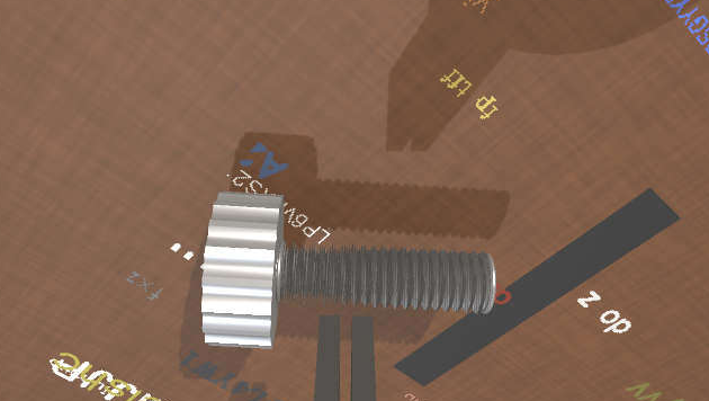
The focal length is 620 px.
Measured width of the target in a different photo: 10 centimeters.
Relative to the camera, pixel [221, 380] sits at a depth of 21 centimeters.
